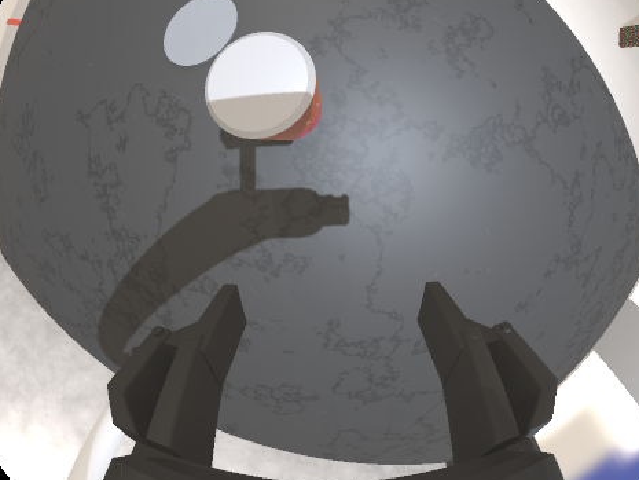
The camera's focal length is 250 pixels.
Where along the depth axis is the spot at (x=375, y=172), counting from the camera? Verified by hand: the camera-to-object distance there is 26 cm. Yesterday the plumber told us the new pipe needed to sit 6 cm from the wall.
26 cm
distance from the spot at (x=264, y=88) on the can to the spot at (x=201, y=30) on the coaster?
20.5 cm
